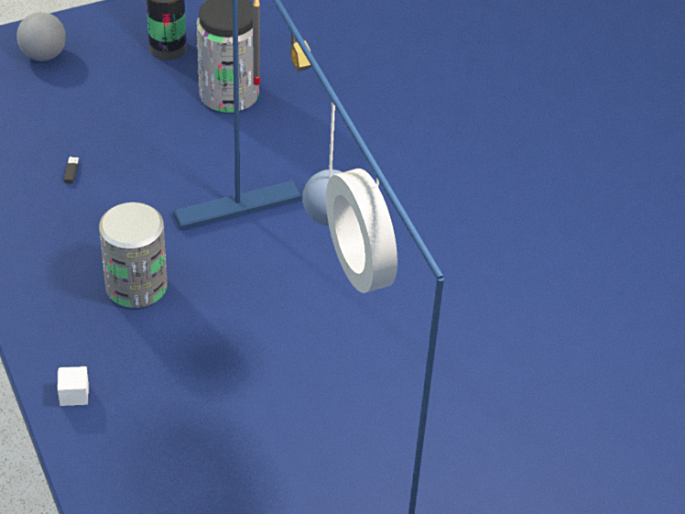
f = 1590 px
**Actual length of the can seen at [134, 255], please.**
About 0.12 meters.

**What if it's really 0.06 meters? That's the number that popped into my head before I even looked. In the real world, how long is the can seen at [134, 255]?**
About 0.12 meters.

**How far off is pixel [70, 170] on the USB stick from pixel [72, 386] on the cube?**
About 0.37 meters.

